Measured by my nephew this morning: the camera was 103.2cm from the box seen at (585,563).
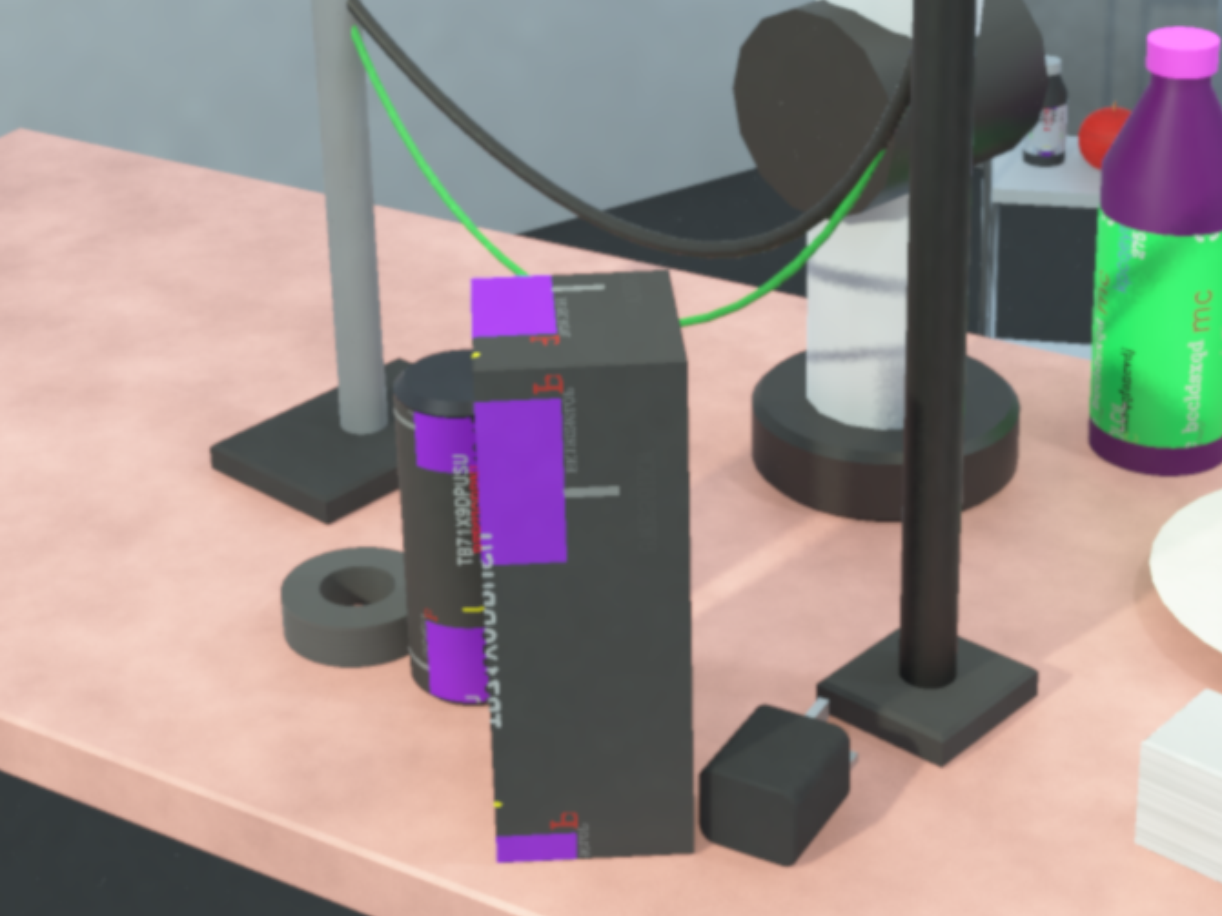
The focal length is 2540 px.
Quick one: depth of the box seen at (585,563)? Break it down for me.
Distance from the camera ~ 103.2 cm (from the question)
Answer: 103.2 cm
